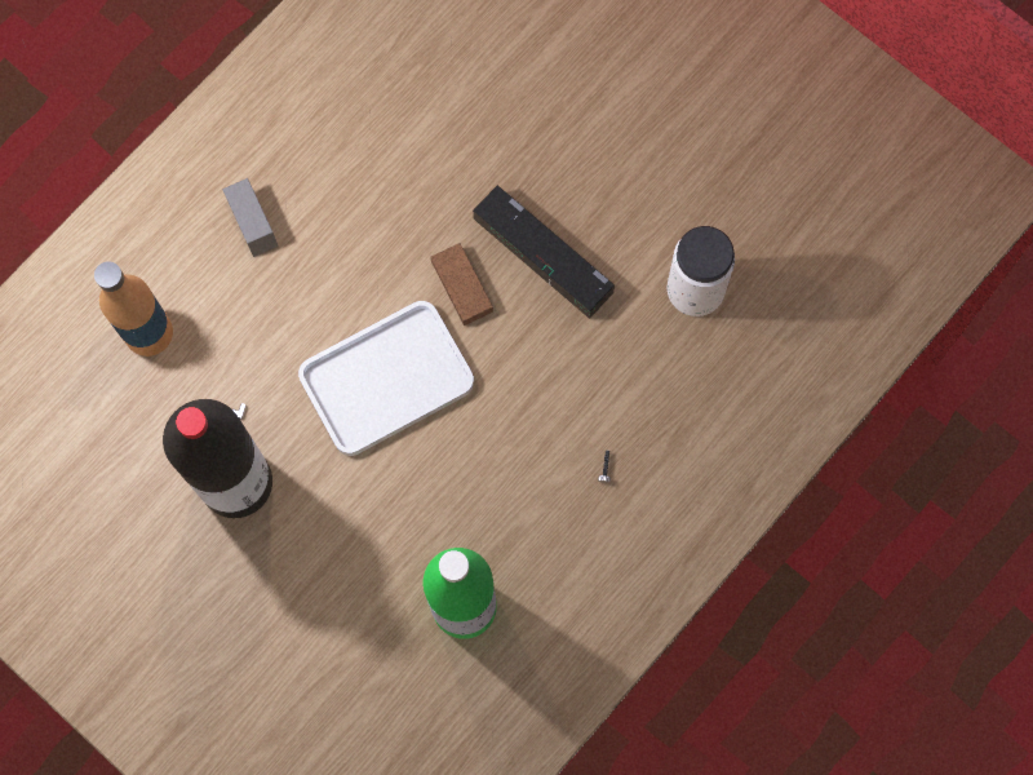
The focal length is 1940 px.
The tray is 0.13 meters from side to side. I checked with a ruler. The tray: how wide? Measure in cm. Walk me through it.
True size = 13.0 cm (as stated)
No estimate is needed, so the answer is 13.0 cm.
